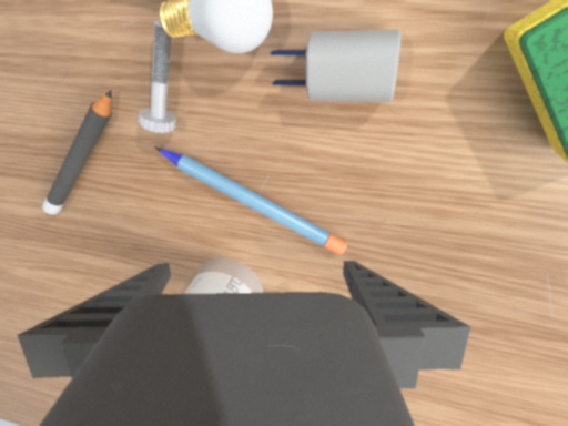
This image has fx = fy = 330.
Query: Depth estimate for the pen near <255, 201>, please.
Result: Roughly 7.8 in.
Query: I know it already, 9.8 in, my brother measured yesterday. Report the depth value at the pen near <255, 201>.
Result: 9.8 in.
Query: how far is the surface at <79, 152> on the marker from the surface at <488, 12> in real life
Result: Roughly 11.2 in.
